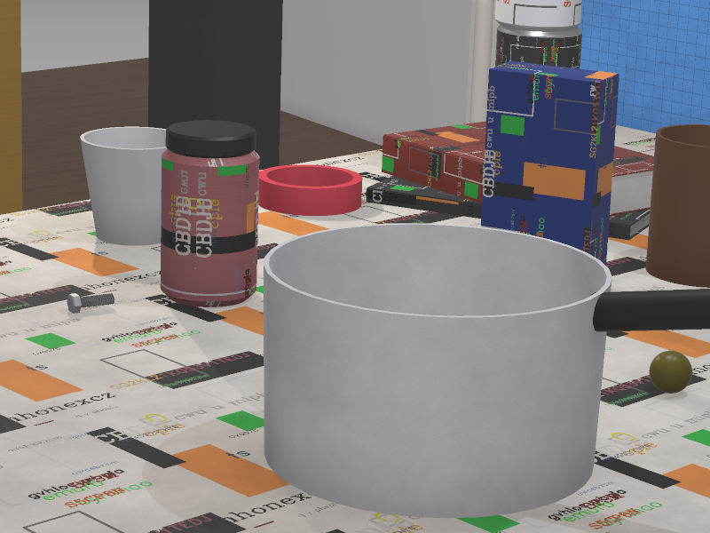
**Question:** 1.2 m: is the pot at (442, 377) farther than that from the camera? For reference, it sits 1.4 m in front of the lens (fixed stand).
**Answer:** Yes

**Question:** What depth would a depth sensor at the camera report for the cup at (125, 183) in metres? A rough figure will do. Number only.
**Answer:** 2.07

